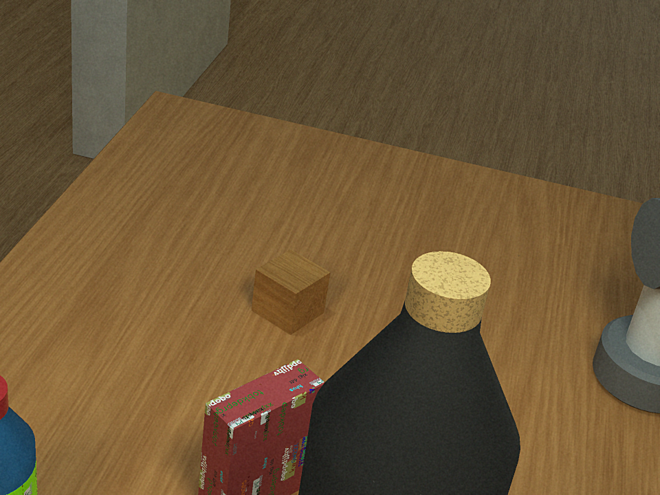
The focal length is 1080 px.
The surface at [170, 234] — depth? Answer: Somewhere near 37.4 inches.
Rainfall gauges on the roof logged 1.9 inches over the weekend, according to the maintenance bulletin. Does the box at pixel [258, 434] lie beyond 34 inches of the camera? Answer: No
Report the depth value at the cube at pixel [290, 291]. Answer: Depth: 32.9 inches.
